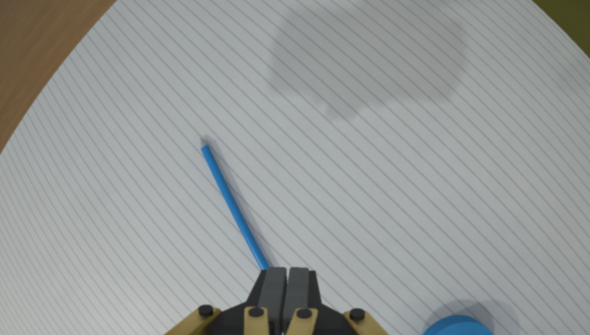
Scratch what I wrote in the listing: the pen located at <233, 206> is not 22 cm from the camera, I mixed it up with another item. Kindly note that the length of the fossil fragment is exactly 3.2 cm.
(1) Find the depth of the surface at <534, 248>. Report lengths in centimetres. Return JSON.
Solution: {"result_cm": 24.2}
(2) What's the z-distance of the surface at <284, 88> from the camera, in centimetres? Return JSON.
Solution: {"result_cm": 28.3}
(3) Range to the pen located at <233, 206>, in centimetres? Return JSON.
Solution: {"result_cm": 27.1}
